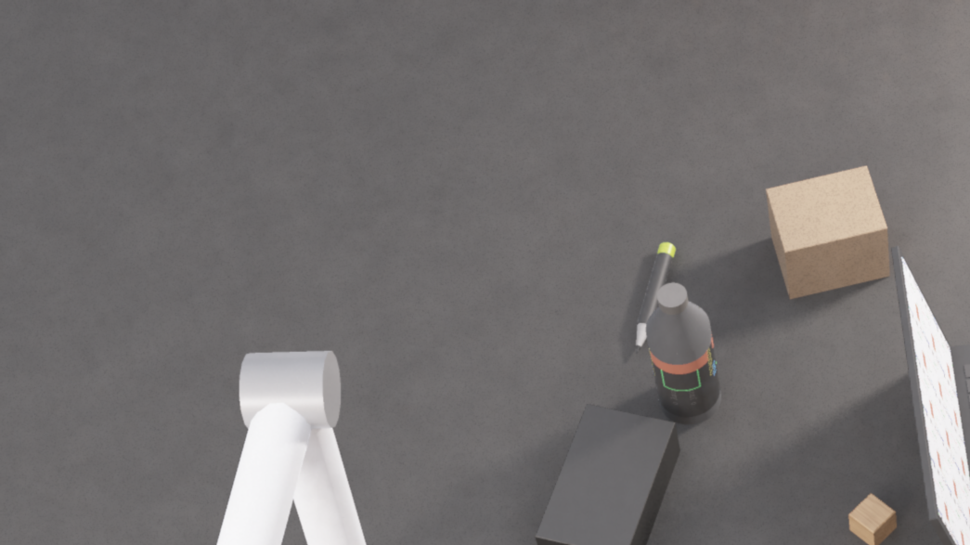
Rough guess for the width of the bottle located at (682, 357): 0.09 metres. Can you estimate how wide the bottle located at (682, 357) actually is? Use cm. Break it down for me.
Distance from the camera ≈ 258.7 cm
Opposite edges: (651, 358), (713, 348)
Span in pixels = sqrt((713 - 651)^2 + (358 - 348)^2) = 63 px
Focal length ≈ 2540 px
Real span = distance from the camera * span in pixels / focal length = 258.7 * 63 / 2540 = 6.4 cm
